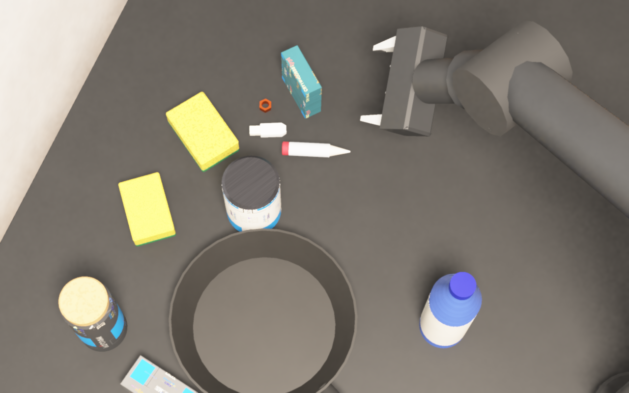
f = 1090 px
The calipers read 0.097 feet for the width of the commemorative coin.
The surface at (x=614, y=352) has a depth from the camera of 5 feet.
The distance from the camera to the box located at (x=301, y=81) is 5 feet.
